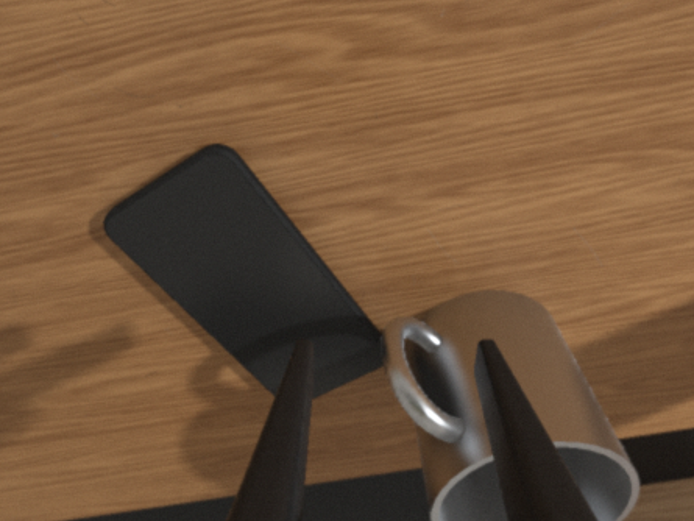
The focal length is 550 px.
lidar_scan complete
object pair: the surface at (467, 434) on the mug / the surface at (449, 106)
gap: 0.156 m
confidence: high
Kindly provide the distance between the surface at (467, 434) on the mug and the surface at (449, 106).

0.156 m

